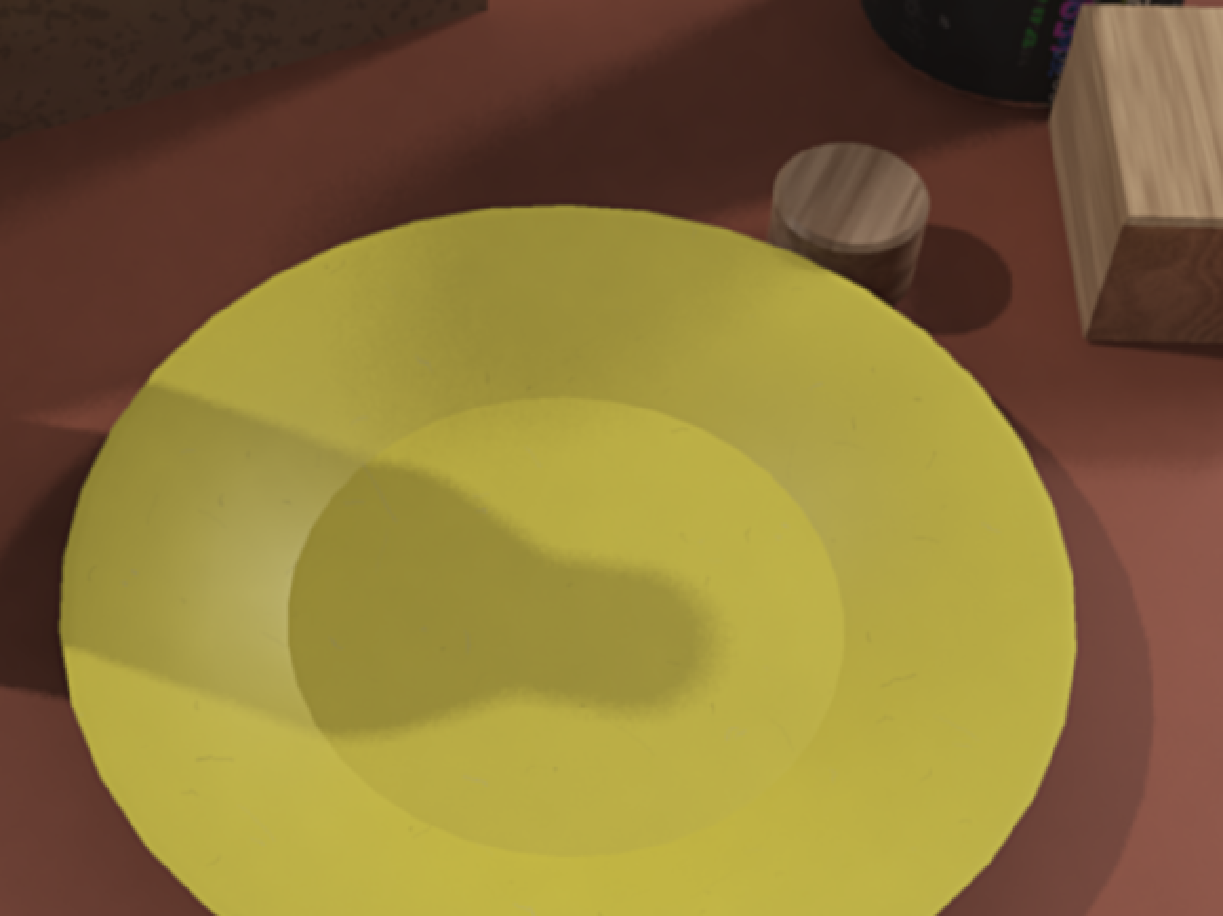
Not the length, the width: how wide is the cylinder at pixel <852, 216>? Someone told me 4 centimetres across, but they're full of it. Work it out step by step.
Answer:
Distance from the camera ≈ 45.4 cm
Opposite edges: (779, 172), (919, 246)
Size in pixels = √((919 - 779)² + (246 - 172)²) = 158 px
Focal length ≈ 2210 px
Actual size = distance from the camera × size in pixels / focal length = 45.4 × 158 / 2210 = 3.2 cm
